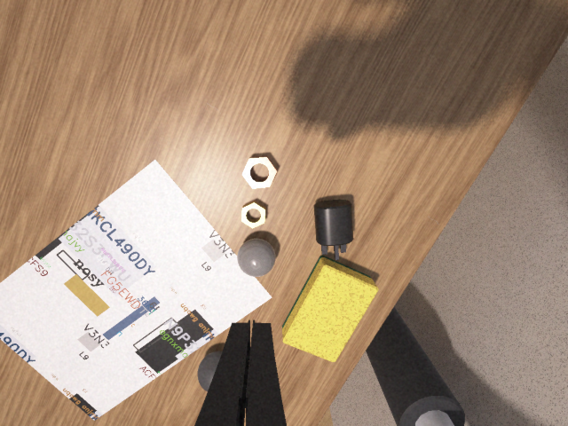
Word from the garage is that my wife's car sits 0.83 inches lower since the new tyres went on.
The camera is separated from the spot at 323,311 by 15 inches.
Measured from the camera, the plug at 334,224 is 14 inches away.
